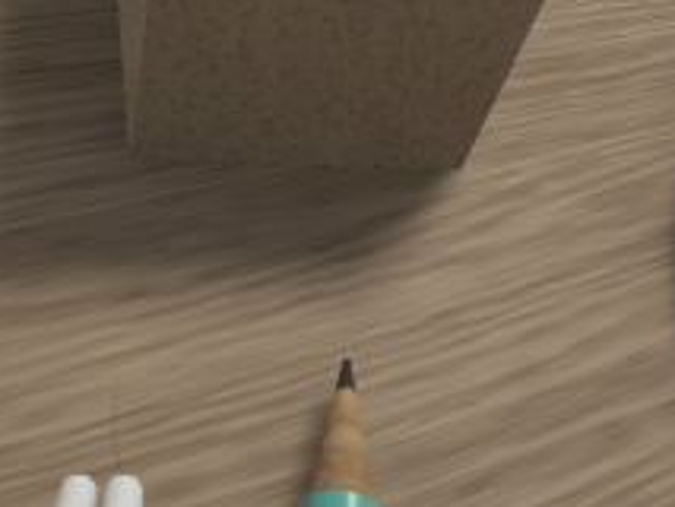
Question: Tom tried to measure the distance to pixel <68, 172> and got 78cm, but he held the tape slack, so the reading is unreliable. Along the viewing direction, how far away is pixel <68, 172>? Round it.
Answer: approx. 17cm

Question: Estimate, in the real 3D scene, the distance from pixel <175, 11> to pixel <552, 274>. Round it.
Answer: approx. 9cm

